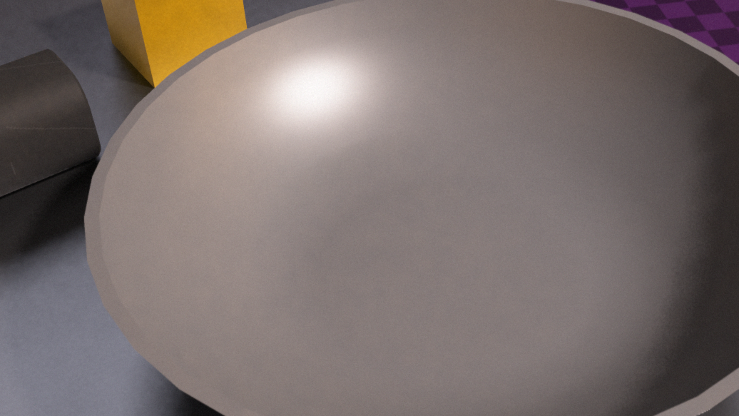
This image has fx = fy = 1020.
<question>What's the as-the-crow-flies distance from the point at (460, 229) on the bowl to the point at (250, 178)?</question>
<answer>53 mm</answer>
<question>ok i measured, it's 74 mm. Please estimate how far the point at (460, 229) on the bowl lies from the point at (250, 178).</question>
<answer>74 mm</answer>
